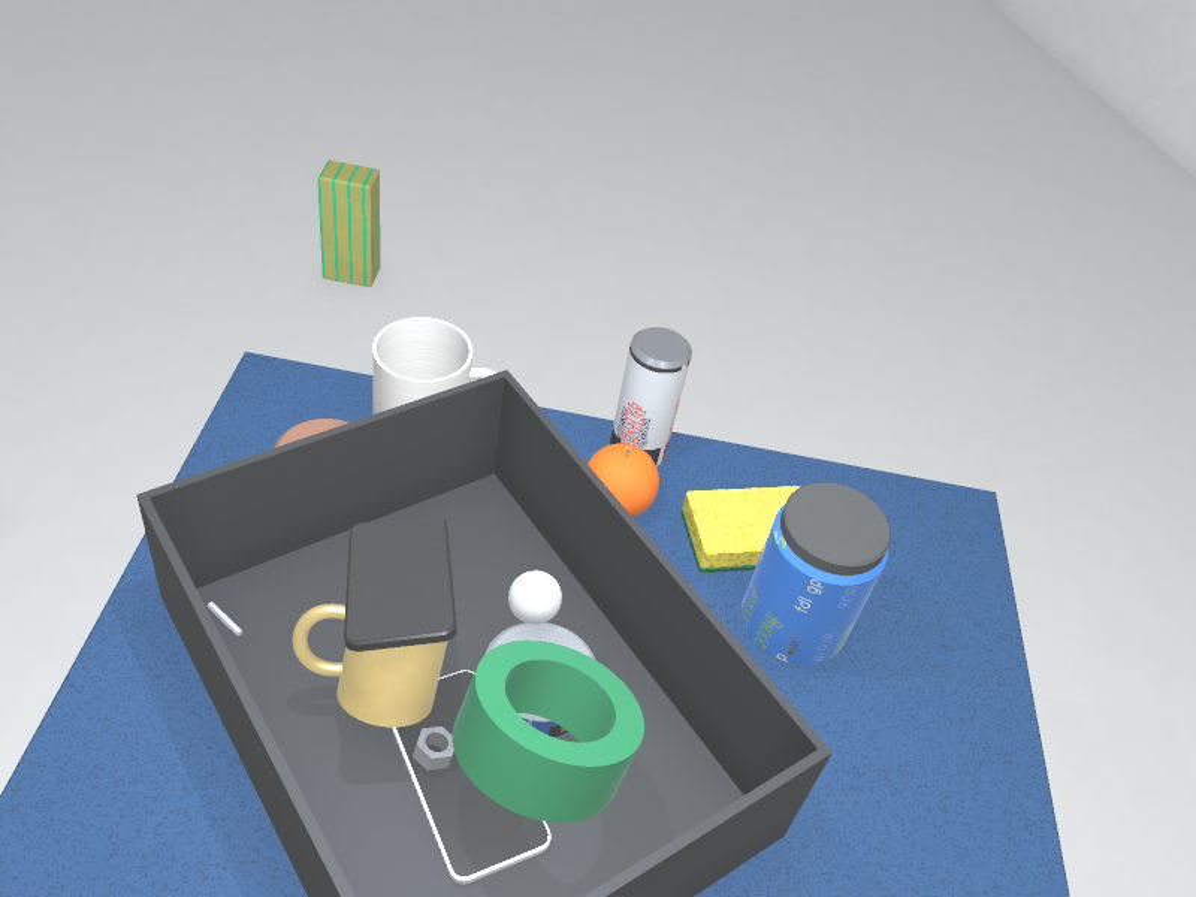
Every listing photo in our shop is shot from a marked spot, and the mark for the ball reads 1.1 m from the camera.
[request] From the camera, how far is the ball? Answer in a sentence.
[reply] That's 1.1 m.
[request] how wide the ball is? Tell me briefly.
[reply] 0.05 m
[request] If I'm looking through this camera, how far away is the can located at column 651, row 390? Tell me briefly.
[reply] Depth: 1.28 m.
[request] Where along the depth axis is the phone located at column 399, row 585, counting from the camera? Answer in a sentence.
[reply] That's 1.03 m.
